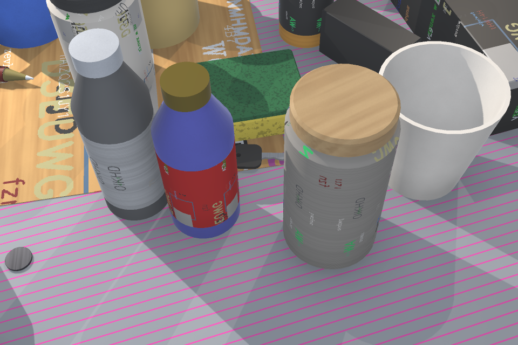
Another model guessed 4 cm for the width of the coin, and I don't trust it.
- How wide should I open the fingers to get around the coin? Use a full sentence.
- The width across the coin works out to 1.9 cm.
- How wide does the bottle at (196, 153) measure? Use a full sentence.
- The width of the bottle at (196, 153) is 5.1 cm.
